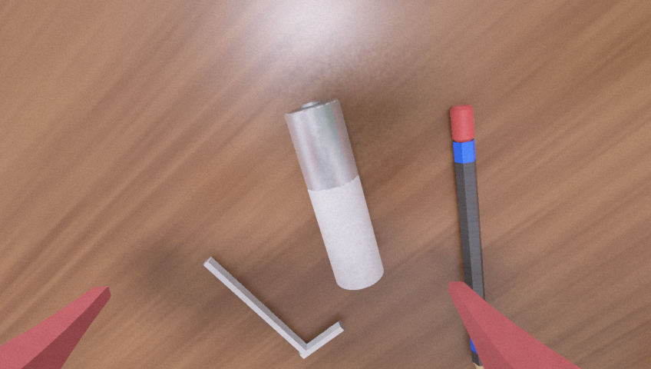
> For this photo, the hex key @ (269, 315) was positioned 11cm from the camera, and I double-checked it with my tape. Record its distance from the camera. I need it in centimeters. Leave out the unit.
11
